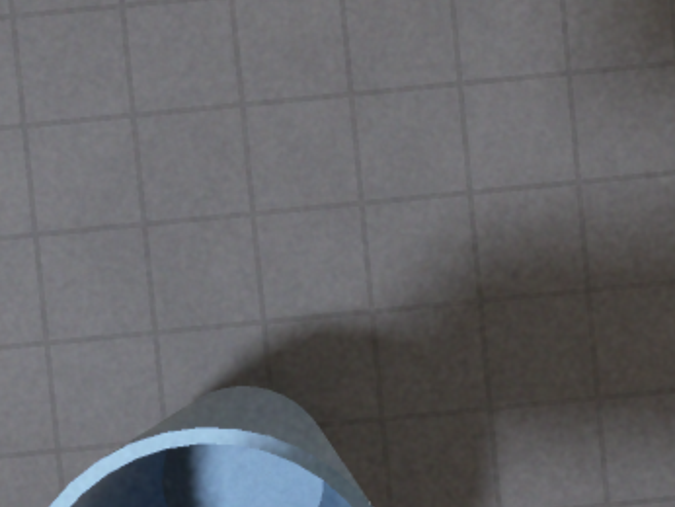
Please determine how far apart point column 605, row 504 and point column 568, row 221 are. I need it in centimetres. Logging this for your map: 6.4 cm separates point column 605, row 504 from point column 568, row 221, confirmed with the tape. 6.4 cm
